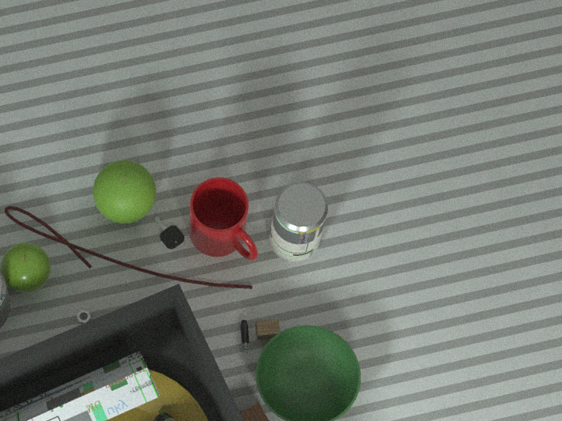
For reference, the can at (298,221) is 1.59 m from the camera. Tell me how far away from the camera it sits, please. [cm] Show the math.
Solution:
Depth ≈ 159.0 cm, as given
So the depth is 159.0 cm.
